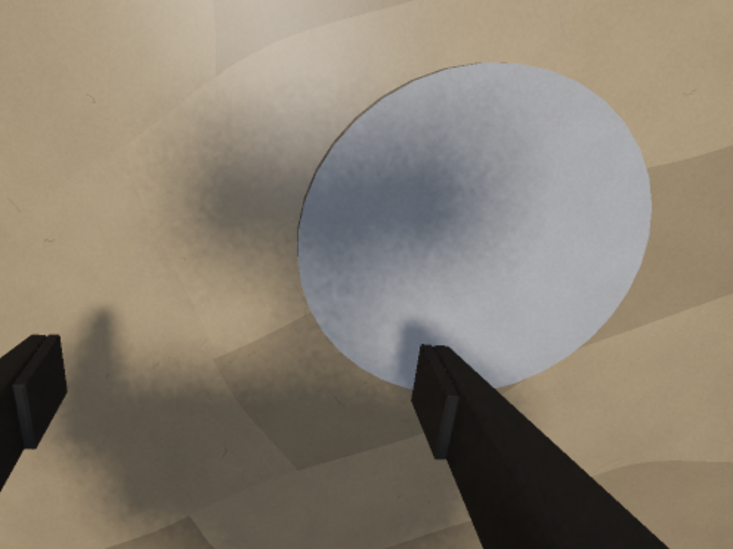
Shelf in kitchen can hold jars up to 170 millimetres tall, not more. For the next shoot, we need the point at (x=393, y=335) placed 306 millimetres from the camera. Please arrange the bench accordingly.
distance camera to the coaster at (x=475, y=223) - 144 millimetres
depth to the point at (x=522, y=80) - 133 millimetres
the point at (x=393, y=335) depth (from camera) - 153 millimetres
